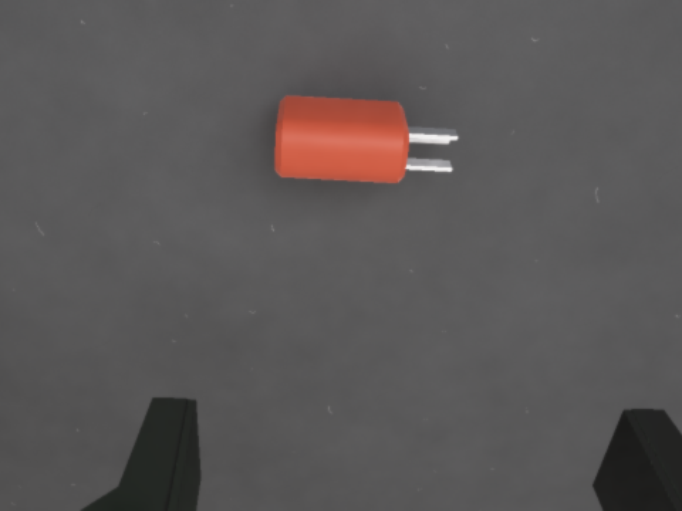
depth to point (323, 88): 0.27 meters
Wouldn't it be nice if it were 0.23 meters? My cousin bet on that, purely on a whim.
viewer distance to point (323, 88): 0.27 meters
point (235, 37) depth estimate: 0.258 meters
